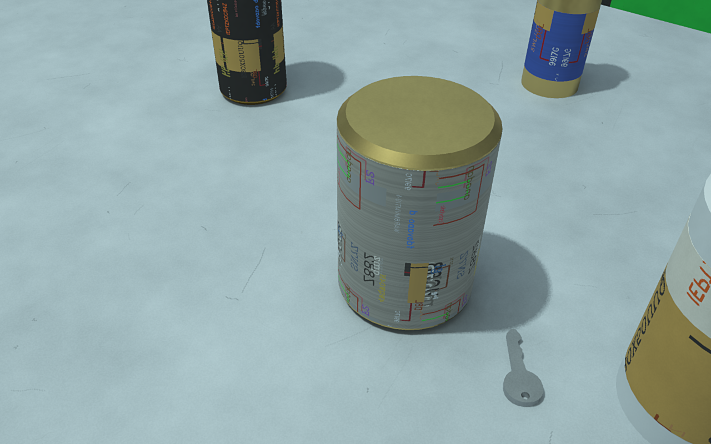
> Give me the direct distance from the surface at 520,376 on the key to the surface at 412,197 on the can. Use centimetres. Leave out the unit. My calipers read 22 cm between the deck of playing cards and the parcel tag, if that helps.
11
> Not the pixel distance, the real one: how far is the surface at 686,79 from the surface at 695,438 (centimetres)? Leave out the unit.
37
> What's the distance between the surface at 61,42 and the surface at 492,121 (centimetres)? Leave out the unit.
45
